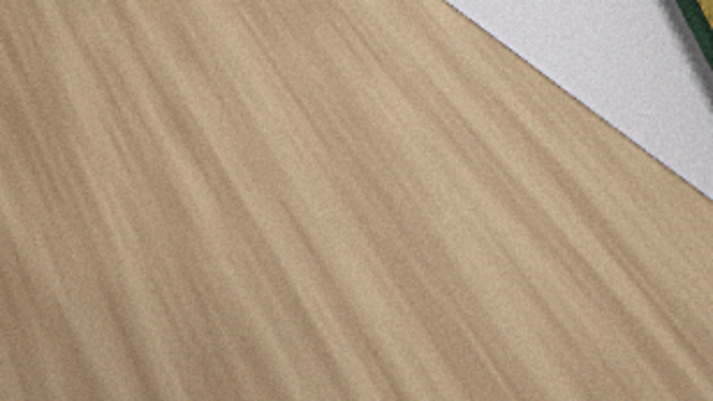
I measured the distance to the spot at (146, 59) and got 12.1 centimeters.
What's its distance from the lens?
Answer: 12.1 centimeters
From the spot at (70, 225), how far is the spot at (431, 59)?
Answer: 5.3 centimeters
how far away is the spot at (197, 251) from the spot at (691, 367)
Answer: 6 centimeters
